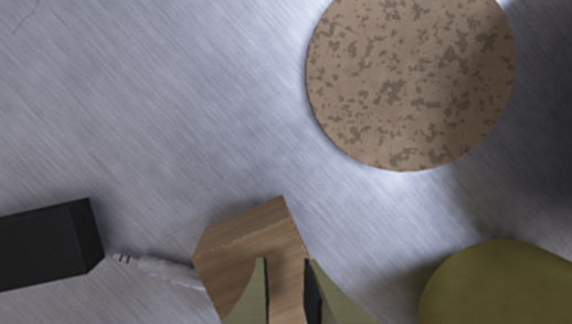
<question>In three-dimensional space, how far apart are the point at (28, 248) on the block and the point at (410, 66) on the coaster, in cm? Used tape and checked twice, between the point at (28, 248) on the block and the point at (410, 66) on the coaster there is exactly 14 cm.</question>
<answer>14 cm.</answer>
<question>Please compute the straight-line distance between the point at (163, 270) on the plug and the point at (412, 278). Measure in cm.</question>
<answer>9 cm.</answer>
